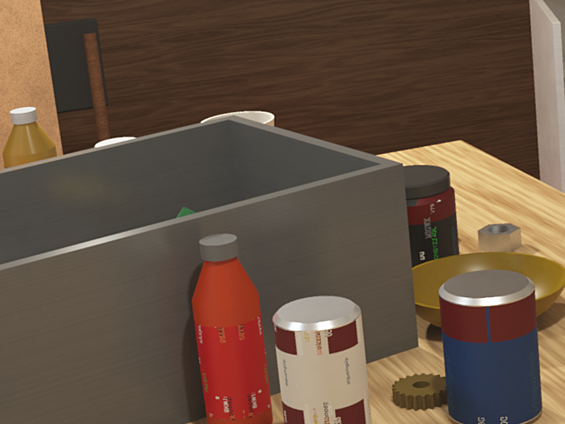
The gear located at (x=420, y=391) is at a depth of 51 inches.
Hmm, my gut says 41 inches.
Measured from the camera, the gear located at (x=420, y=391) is 51 inches away.
